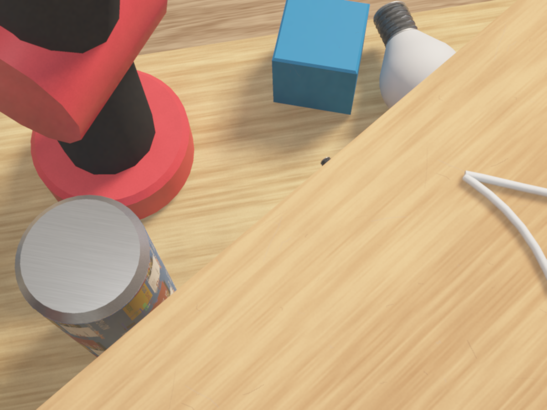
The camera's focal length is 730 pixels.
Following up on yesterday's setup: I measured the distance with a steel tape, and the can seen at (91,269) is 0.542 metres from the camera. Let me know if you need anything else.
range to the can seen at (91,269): 0.542 metres
